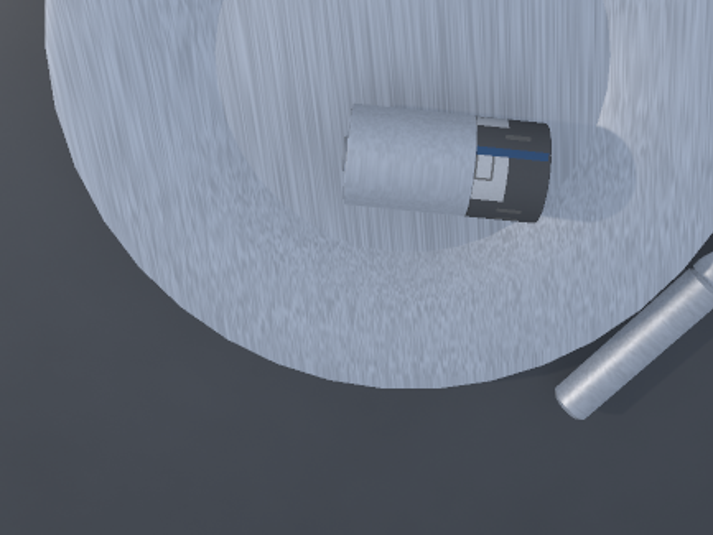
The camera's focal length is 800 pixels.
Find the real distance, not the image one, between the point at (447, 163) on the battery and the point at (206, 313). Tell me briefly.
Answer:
Looks like 8.3 cm.
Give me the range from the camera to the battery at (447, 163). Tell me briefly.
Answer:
Maybe 19.2 cm.
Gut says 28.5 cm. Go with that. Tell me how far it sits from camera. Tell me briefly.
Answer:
19.2 cm or so.
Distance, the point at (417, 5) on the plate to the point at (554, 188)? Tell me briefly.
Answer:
Around 6.2 cm.
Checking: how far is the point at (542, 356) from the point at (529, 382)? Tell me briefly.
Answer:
Approximately 2.3 cm.
